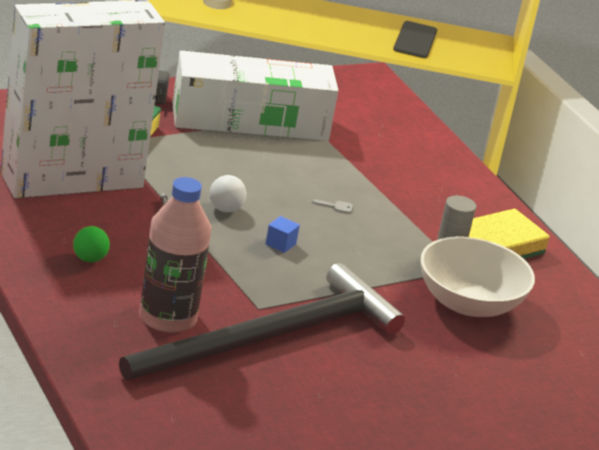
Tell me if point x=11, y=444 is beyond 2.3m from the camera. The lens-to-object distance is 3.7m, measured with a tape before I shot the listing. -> Yep
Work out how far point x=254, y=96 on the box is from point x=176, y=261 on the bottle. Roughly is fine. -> 0.6m
